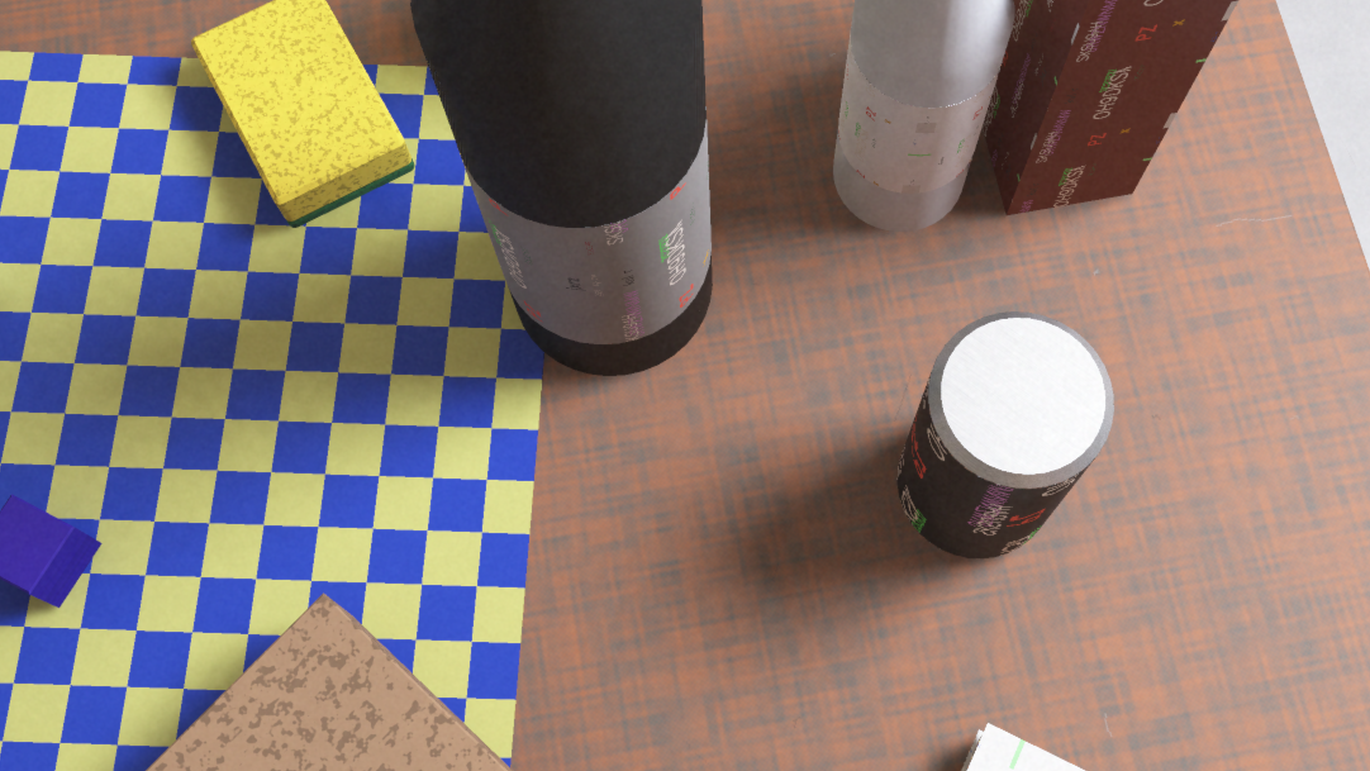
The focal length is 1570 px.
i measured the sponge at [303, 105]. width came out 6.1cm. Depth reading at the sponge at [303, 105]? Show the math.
True span = 6.1 cm, as given
Edge pixels: (241, 136), (365, 71)
Span in the image = √((365 − 241)² + (136 − 71)²) = 140 px
Depth = focal length × true span ÷ span in the image = 1570 × 6.1 ÷ 140 = 68.4 cm
